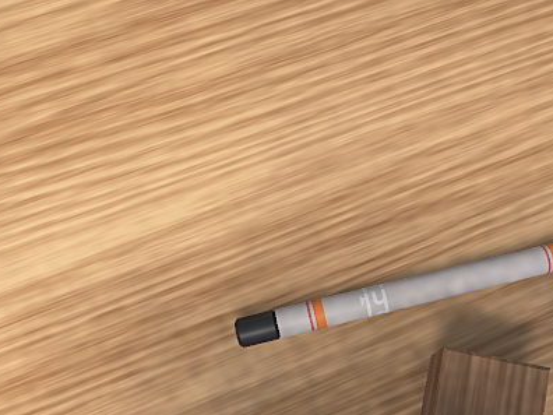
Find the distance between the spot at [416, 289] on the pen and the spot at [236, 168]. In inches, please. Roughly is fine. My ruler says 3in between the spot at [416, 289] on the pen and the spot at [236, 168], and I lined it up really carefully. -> 3in
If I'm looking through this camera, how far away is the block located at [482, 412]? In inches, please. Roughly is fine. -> 7in
